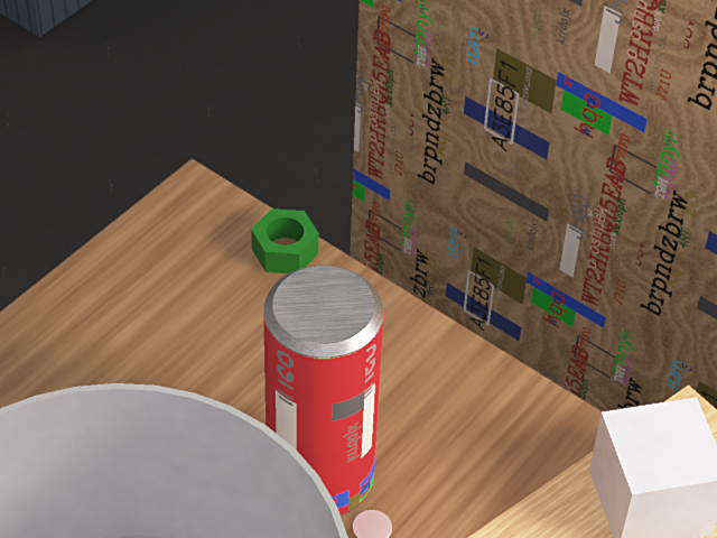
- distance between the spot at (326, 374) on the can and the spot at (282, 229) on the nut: 21.9 centimetres
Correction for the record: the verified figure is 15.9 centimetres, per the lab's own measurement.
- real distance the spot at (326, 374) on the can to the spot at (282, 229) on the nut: 15.9 centimetres
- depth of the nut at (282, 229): 70.9 centimetres
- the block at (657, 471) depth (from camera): 59.9 centimetres
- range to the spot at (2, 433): 55.3 centimetres
